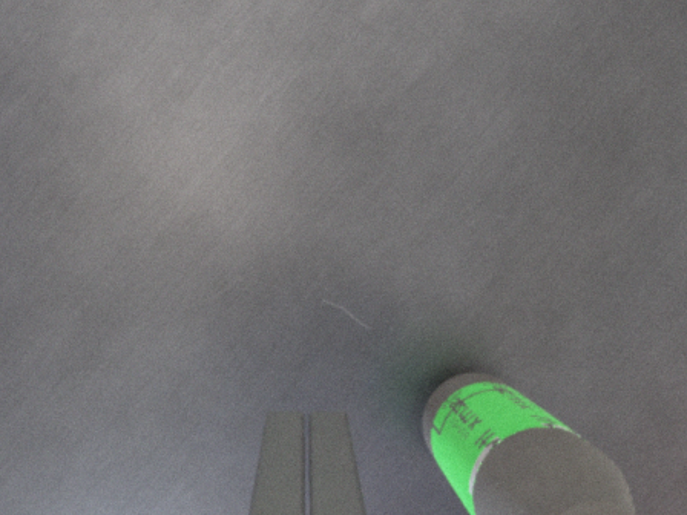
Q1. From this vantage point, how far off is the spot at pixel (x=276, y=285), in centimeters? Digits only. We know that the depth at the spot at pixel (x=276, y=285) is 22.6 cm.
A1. 22.6

